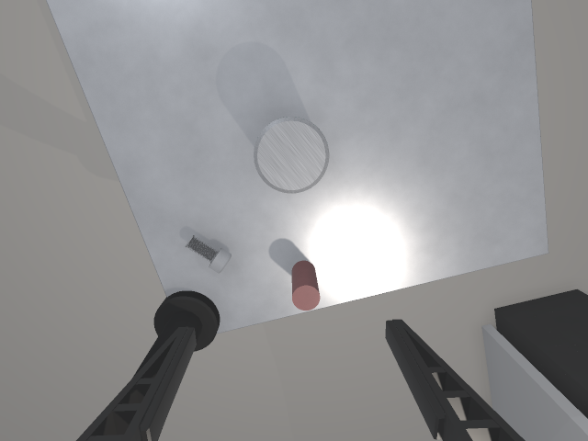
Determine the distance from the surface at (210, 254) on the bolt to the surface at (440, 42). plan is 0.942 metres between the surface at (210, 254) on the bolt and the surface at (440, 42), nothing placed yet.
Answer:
Between the surface at (210, 254) on the bolt and the surface at (440, 42), the distance is 0.385 metres.
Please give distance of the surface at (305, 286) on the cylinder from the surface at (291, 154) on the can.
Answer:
The 3D distance between the surface at (305, 286) on the cylinder and the surface at (291, 154) on the can comes to 0.159 metres.
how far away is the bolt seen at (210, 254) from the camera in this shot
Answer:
The bolt seen at (210, 254) is at a depth of 0.442 metres.
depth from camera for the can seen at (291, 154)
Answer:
The depth of the can seen at (291, 154) is 0.323 metres.
